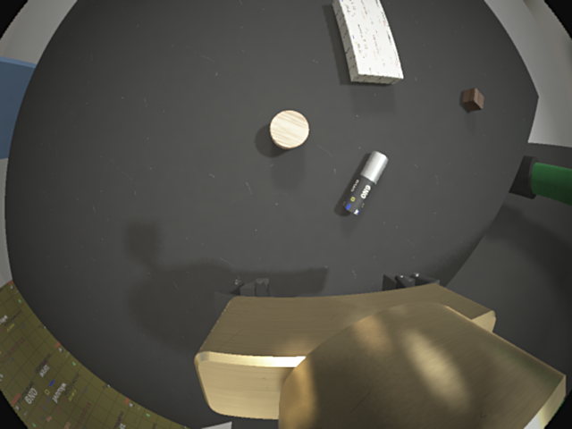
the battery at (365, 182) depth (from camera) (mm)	188
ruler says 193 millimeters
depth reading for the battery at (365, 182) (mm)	193
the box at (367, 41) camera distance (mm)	148
